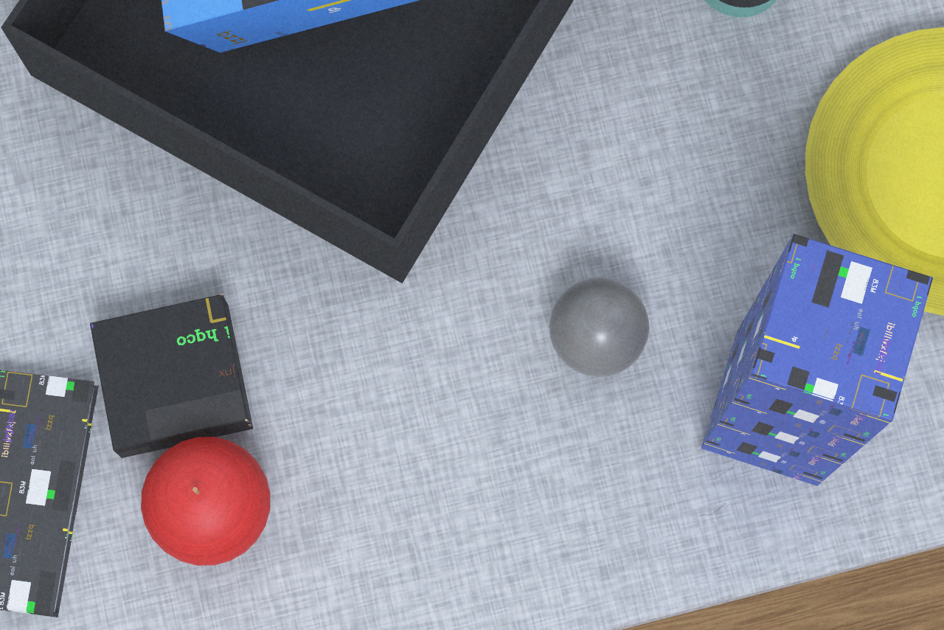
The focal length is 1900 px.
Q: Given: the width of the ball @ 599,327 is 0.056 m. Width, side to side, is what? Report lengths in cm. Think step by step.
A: Physical span = 5.6 cm (given)
So the width is 5.6 cm.
